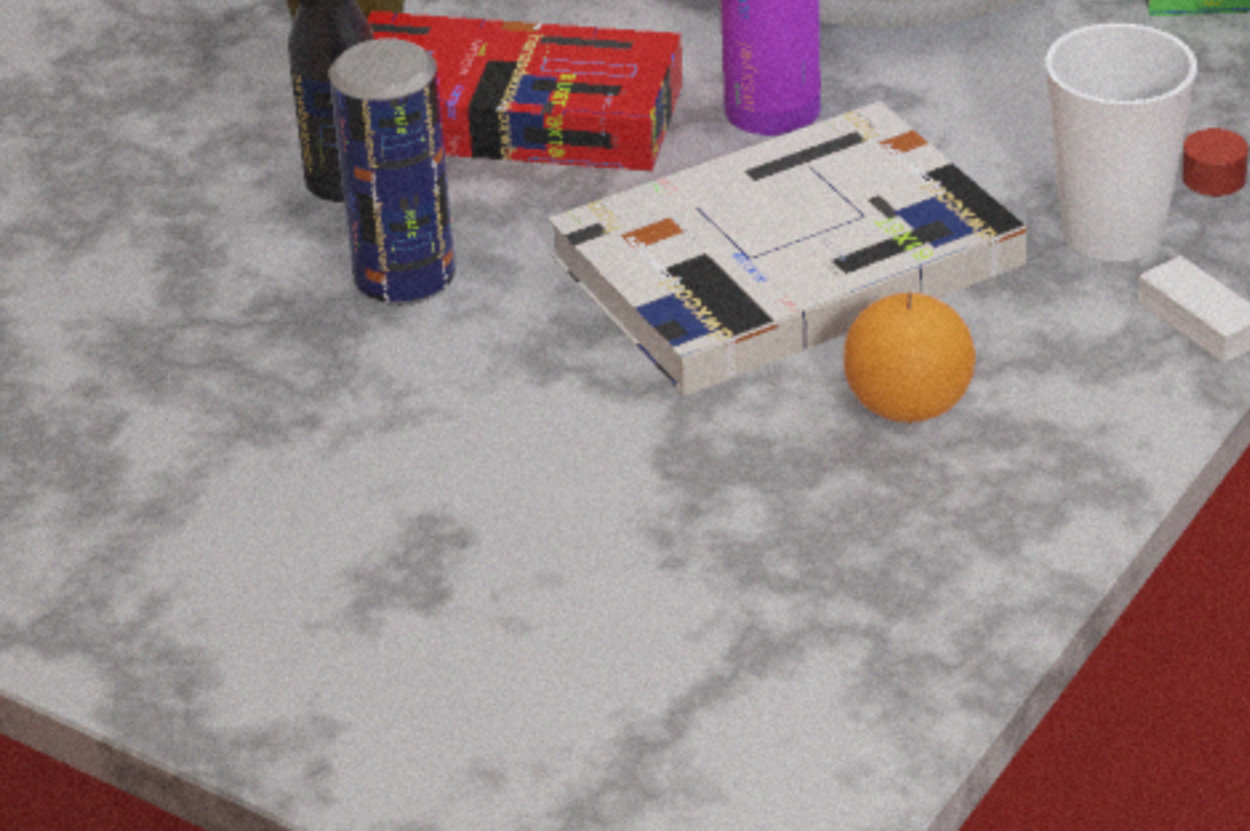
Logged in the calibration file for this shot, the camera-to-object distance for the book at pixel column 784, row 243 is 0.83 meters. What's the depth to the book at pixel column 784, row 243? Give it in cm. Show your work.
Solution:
Distance from the camera: about 83.0 cm (from the question)
There's nothing to calculate: the depth is 83.0 cm.
